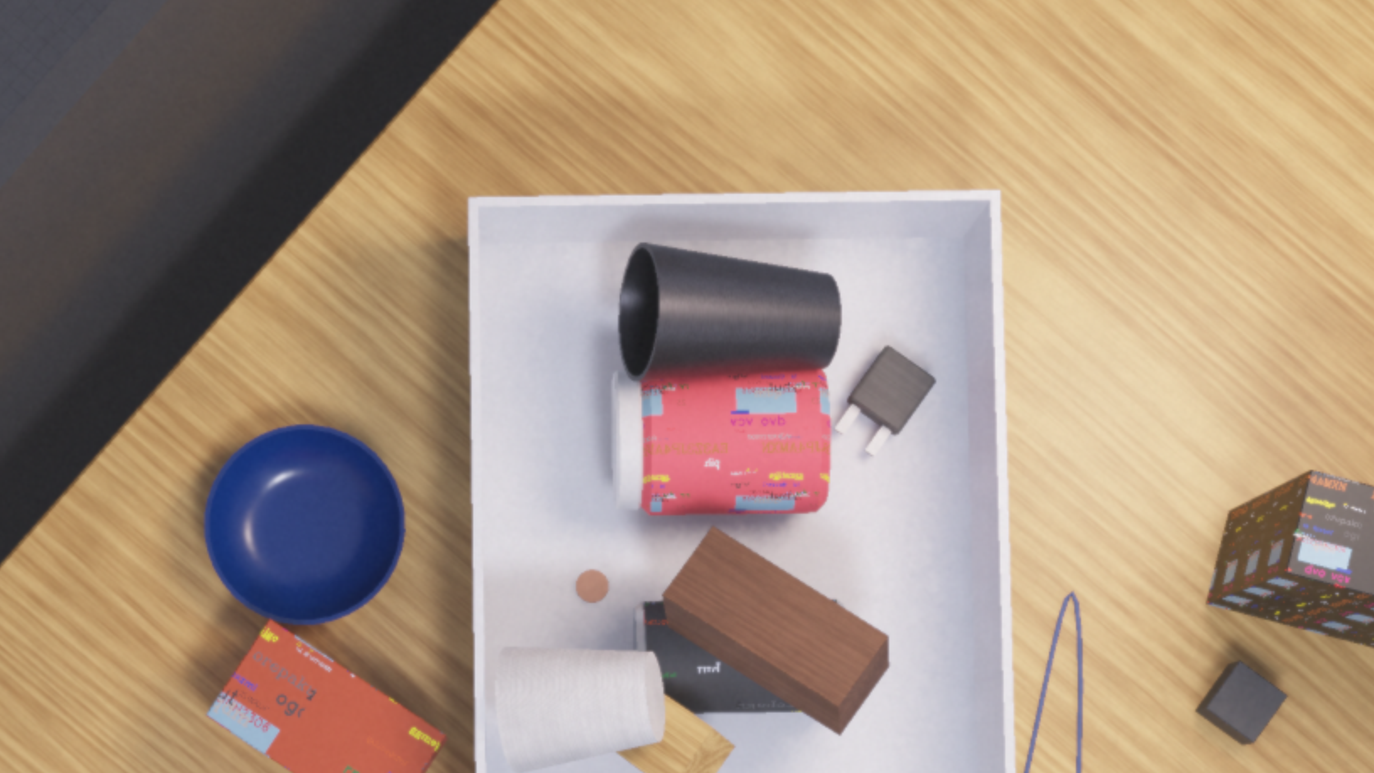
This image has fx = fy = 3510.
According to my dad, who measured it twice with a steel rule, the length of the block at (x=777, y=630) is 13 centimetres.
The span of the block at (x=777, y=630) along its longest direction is 13 centimetres.
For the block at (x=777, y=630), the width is 7 centimetres.
